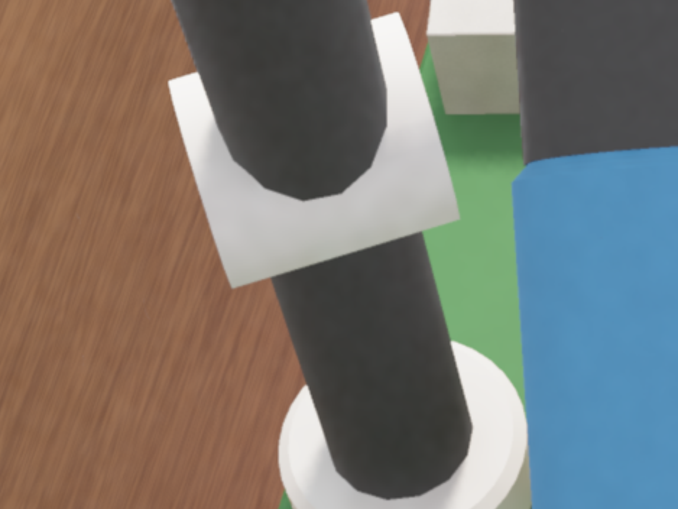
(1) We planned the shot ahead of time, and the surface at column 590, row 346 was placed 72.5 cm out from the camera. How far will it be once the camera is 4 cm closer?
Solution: That would be 68.5 cm.
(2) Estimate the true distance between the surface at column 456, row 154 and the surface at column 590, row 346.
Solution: It comes to 91.9 cm.
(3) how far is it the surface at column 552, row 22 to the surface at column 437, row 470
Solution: I get 74.6 cm.
